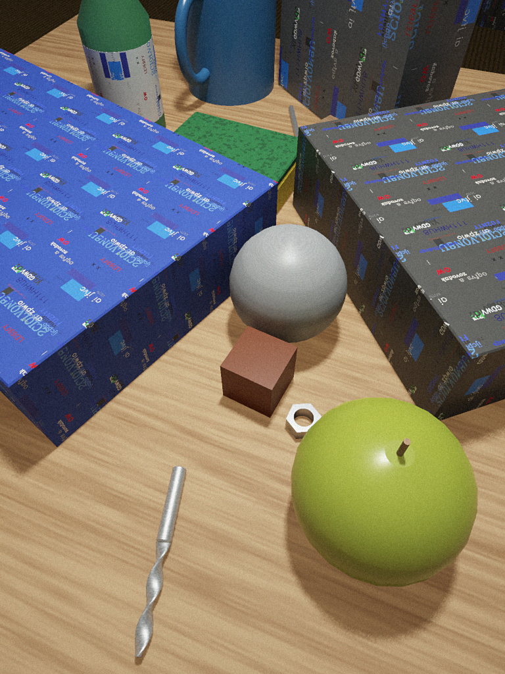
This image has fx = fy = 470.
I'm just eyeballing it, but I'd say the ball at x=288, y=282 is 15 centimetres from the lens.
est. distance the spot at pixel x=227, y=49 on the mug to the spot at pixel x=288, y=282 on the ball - 29.4 centimetres
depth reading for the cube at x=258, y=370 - 23.6 centimetres
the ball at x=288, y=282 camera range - 23.3 centimetres
